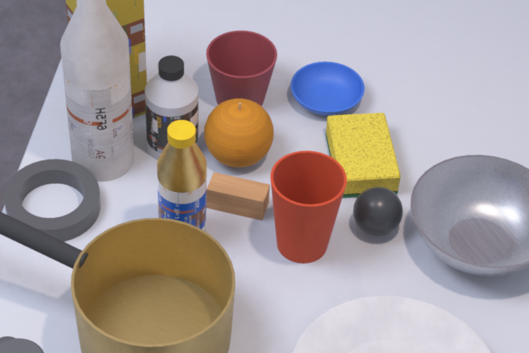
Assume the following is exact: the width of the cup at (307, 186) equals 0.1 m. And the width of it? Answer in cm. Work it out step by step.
Physical size ≈ 10.0 cm (as stated)
No estimate is needed, so the answer is 10.0 cm.
